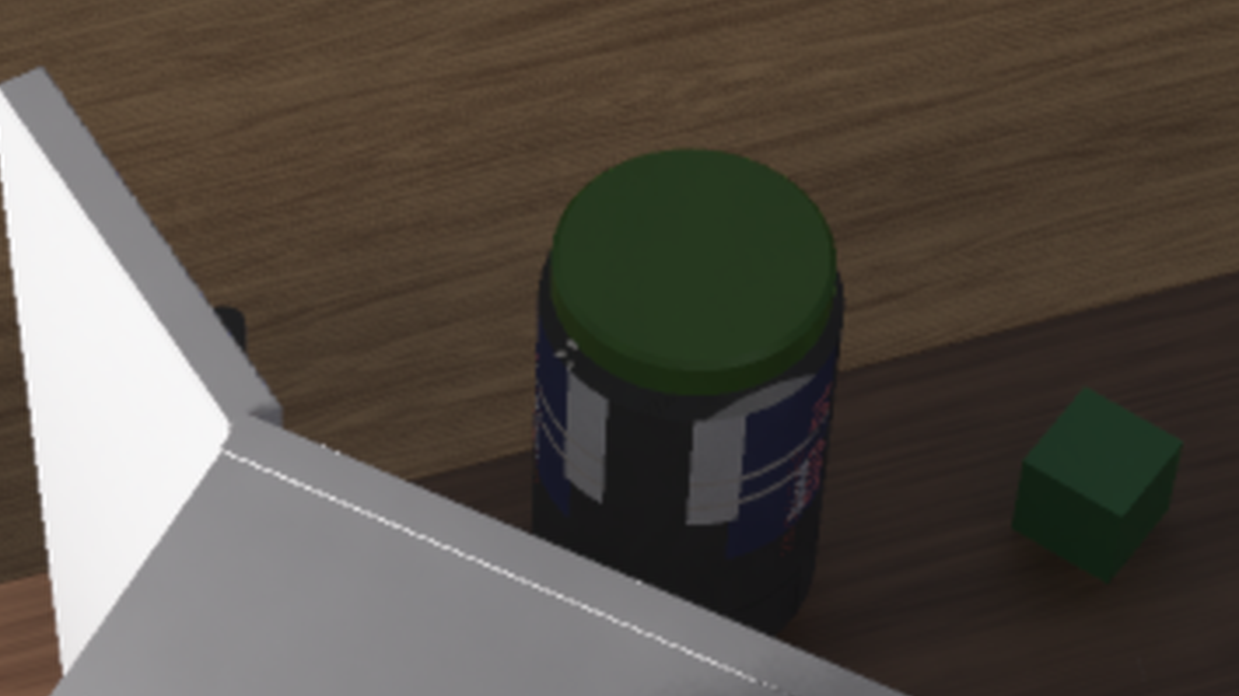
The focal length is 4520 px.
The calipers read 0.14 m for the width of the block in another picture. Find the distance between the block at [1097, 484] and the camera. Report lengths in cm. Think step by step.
Real size ~ 4.4 cm
Opposite edges: (1033, 449), (1158, 520)
Size in the image = sqrt((1158 - 1033)**2 + (520 - 449)**2) = 144 px
Depth = focal length * real size / size in the image = 4520 * 4.4 / 144 = 138.1 cm
